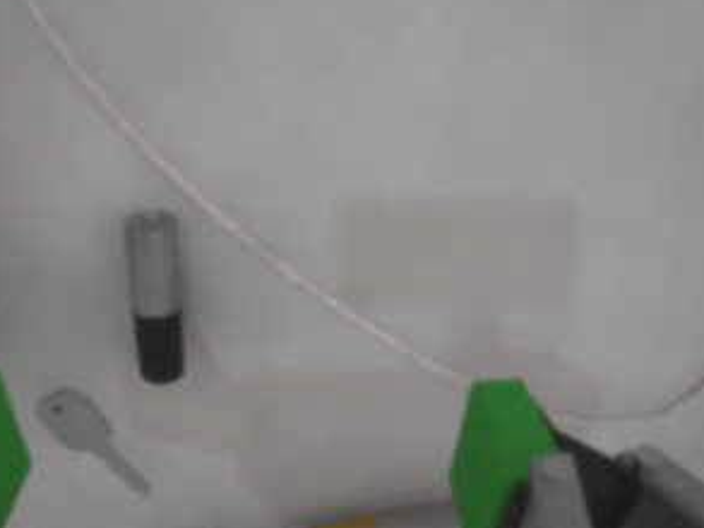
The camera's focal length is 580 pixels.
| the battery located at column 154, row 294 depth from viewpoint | 147 mm |
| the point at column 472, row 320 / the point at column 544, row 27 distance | 82 mm |
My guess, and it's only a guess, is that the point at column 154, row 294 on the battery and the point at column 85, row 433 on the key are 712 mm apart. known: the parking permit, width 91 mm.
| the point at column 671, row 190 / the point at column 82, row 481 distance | 231 mm |
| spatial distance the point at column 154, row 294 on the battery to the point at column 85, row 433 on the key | 79 mm |
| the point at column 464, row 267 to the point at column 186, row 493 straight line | 135 mm |
